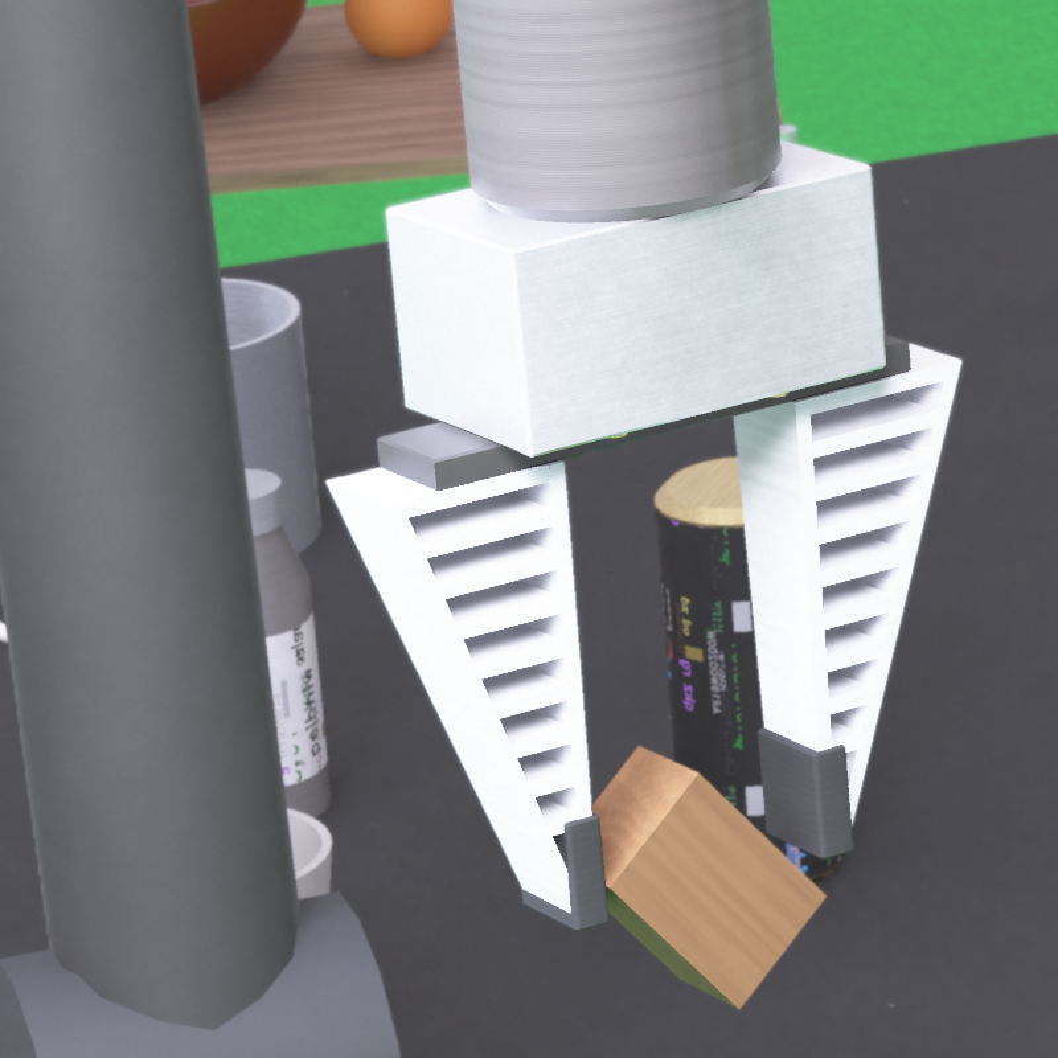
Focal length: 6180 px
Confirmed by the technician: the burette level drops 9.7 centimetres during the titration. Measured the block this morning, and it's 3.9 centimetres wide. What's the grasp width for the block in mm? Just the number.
39
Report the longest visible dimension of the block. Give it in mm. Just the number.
58
